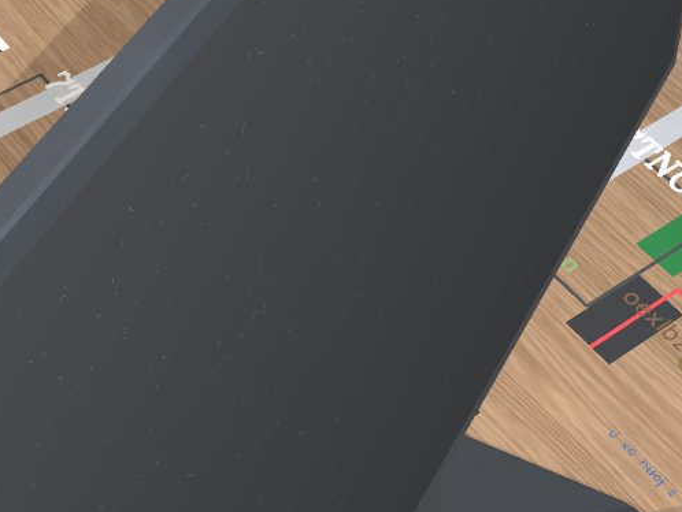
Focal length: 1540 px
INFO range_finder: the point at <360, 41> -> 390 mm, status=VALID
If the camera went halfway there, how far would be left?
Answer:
195 mm
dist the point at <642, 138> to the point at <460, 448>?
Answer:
about 264 mm
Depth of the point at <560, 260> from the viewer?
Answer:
about 712 mm
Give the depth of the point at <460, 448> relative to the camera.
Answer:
about 811 mm
